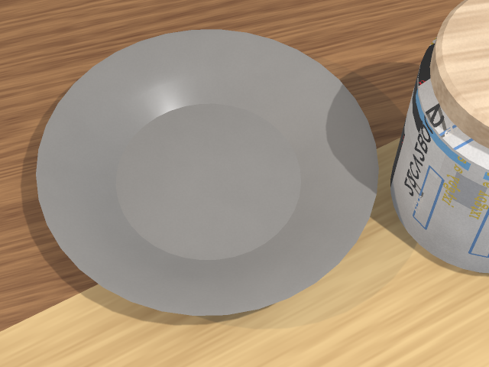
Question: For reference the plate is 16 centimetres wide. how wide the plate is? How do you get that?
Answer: True size ≈ 16.0 cm, as given
No estimate is needed, so the answer is 16.0 cm.
